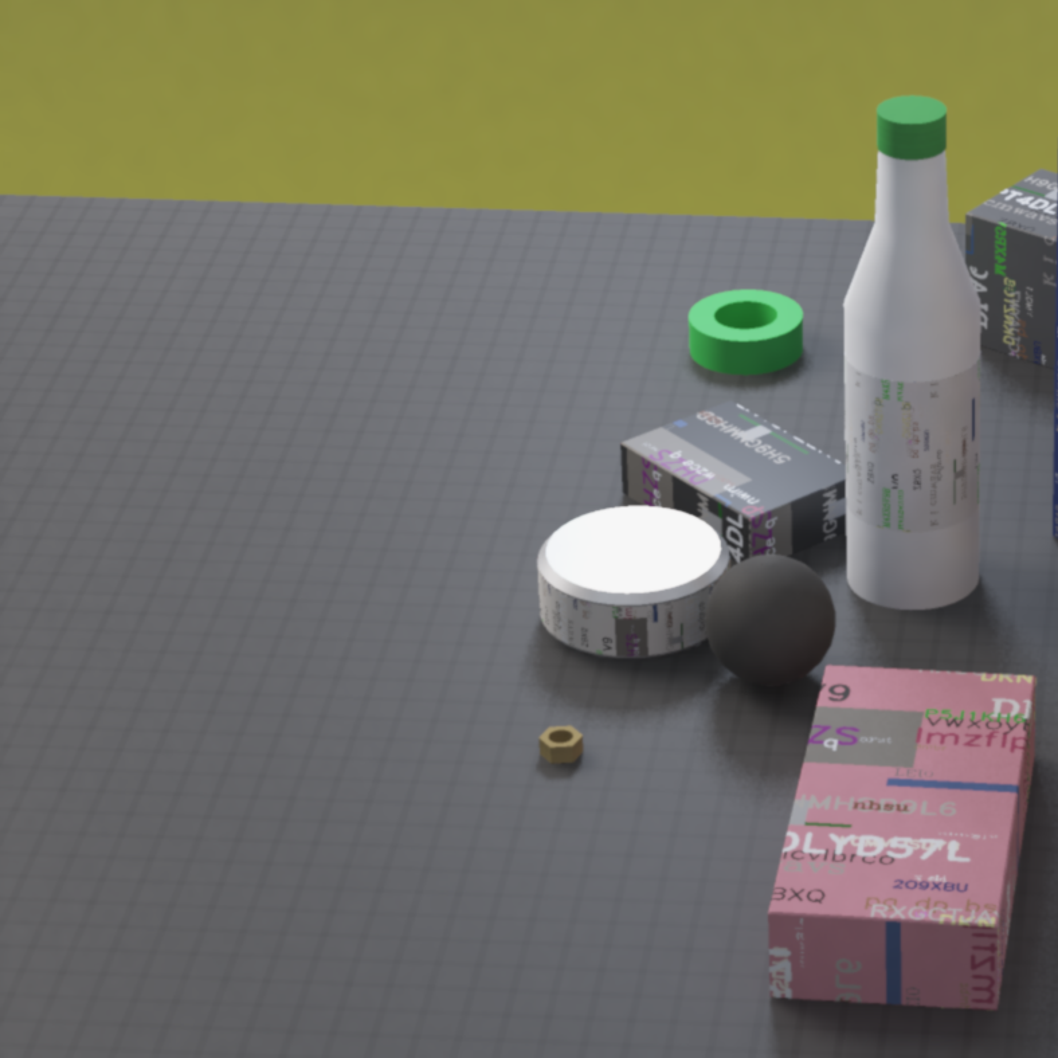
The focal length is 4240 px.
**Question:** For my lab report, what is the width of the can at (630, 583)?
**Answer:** ~0.08 metres

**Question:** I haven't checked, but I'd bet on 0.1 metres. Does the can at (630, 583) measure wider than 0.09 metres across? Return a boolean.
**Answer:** false

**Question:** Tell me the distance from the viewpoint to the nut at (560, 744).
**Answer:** ~1.79 metres

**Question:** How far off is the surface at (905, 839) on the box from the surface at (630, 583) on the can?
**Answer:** ~0.24 metres

